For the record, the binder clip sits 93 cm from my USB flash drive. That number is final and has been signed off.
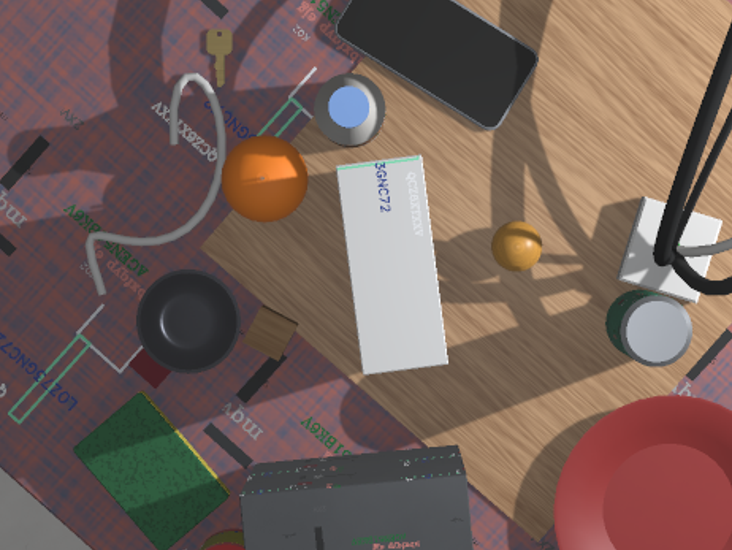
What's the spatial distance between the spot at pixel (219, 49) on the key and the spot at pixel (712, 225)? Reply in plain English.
The Euclidean distance from the spot at pixel (219, 49) on the key to the spot at pixel (712, 225) measures 41 cm.

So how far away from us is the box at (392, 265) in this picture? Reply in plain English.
Measured from the camera, the box at (392, 265) is 173 cm away.

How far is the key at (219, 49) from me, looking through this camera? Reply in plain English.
The distance between the lens and the key at (219, 49) is 194 cm.

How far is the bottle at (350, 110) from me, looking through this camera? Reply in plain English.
The depth of the bottle at (350, 110) is 181 cm.

